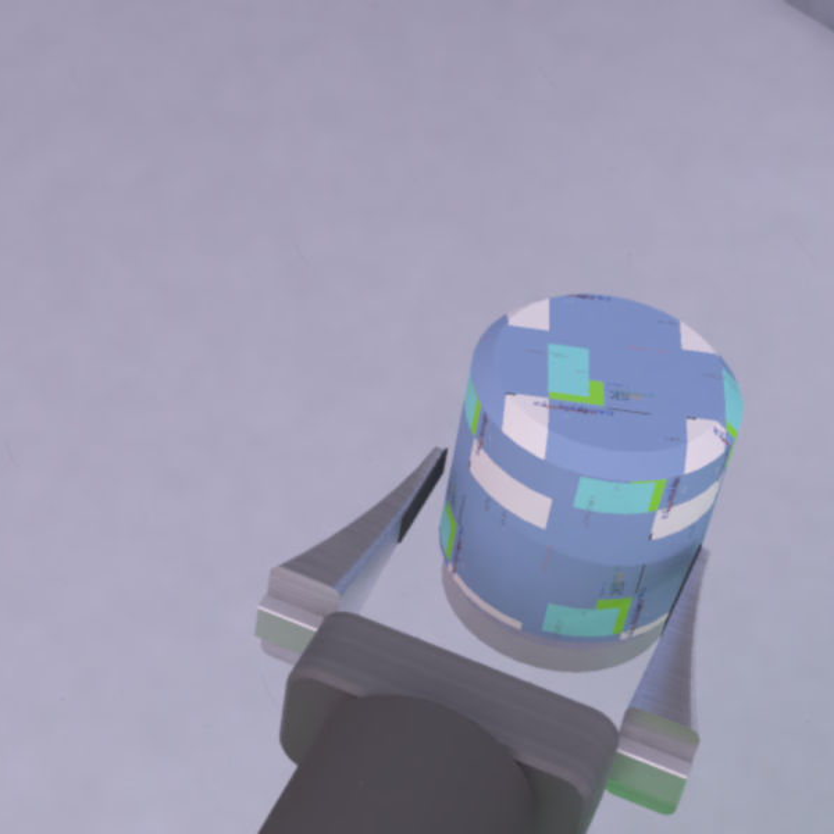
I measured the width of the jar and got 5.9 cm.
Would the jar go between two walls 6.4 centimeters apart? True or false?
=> true
